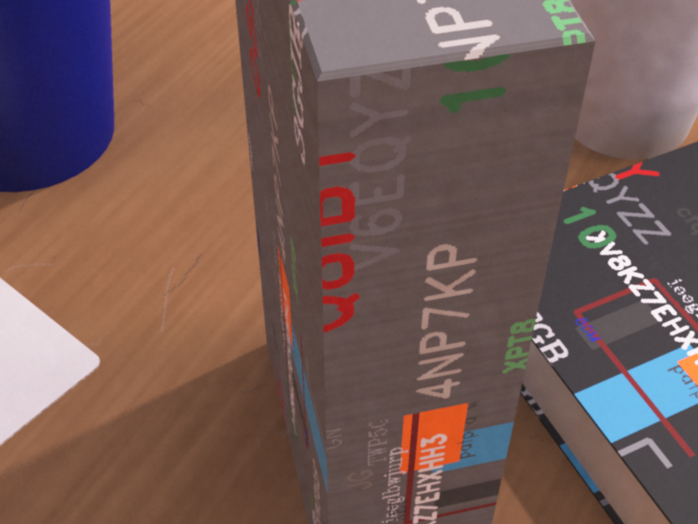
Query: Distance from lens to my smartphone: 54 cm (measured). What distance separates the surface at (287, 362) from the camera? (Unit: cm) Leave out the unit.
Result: 25.7
